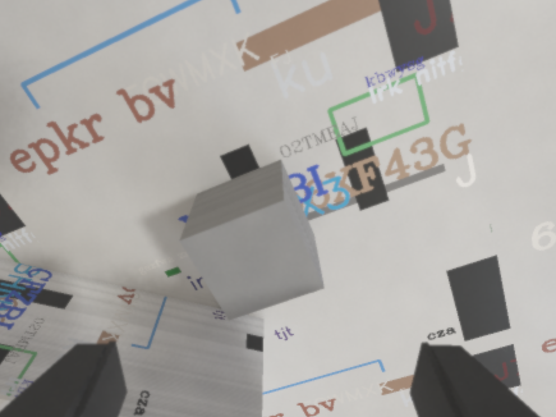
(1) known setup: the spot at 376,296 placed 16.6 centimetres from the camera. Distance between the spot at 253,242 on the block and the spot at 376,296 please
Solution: Straight line: 7.3 centimetres.
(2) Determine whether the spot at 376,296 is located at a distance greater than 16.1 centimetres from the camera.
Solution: yes
